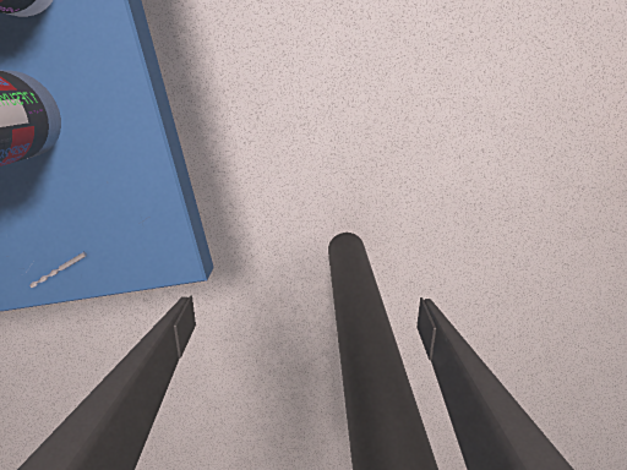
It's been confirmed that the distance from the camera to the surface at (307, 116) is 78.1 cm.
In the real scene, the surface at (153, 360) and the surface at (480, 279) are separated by 90.4 cm, point to point.
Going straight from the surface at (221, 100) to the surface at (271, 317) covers 47.6 cm.
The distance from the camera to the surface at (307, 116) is 78.1 cm.
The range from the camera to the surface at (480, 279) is 90.8 cm.
